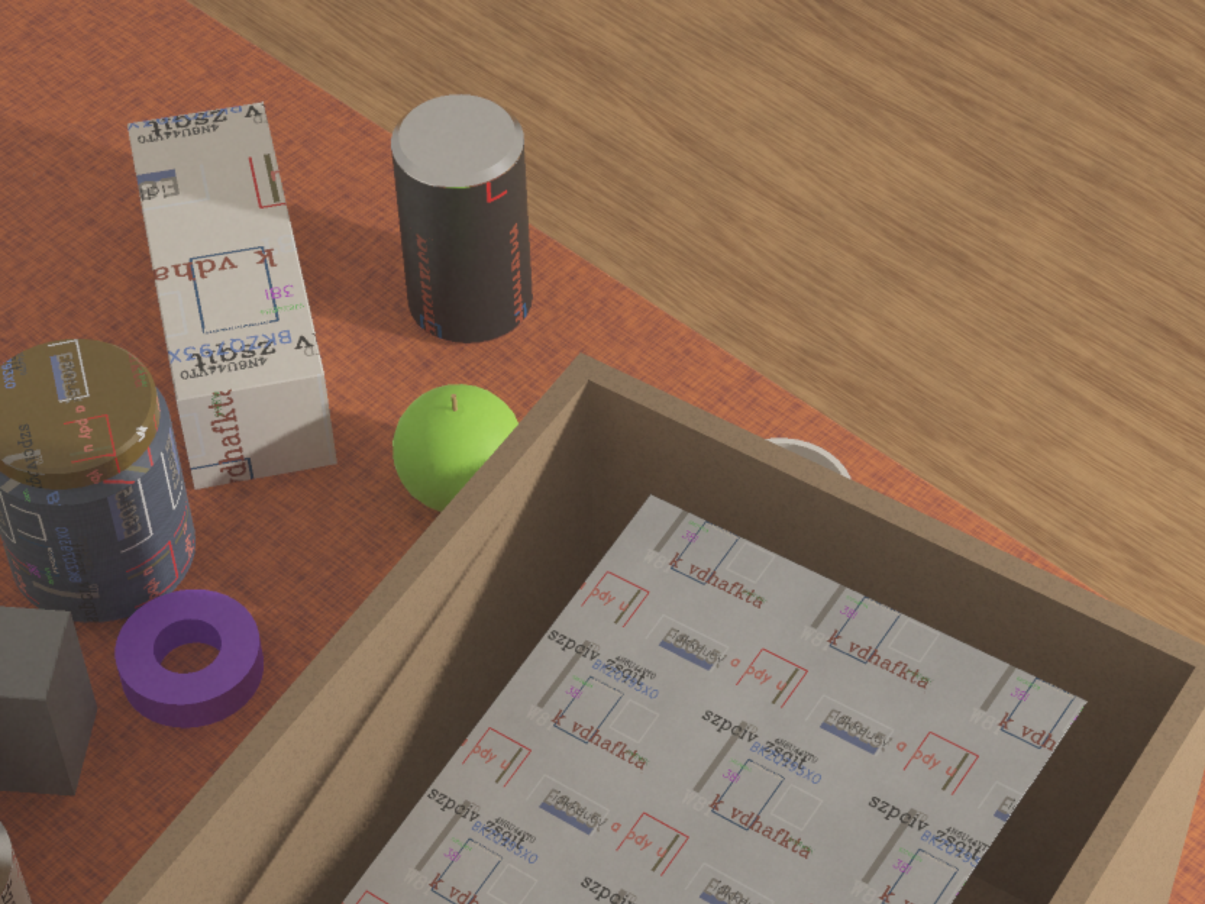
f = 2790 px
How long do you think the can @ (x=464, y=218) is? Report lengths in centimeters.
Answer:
roughly 13.2 cm
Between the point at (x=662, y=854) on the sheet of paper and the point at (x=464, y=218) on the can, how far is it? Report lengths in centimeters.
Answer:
roughly 45.8 cm
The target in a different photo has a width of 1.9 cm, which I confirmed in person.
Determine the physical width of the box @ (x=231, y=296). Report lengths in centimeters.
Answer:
roughly 7.1 cm
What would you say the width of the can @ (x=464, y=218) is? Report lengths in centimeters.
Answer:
roughly 6.4 cm
